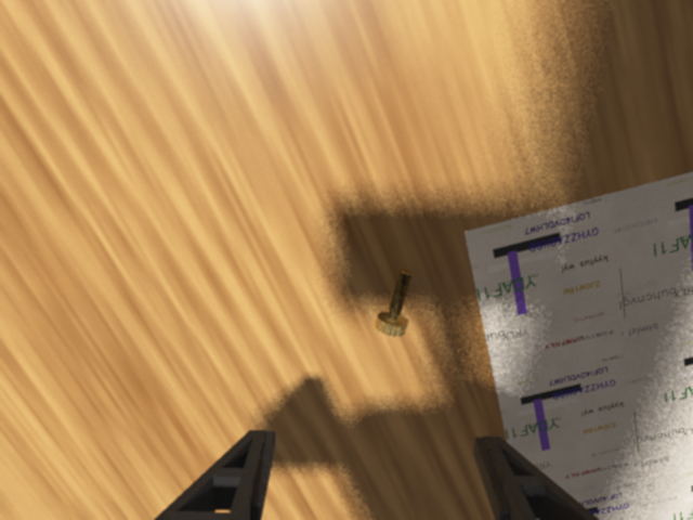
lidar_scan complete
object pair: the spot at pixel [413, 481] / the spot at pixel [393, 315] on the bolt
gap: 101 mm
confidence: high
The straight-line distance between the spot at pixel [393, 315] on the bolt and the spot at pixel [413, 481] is 101 mm.
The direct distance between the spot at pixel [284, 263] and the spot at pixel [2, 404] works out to 155 mm.
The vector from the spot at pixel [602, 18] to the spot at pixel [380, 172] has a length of 101 mm.
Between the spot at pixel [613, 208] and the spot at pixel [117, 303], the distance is 221 mm.
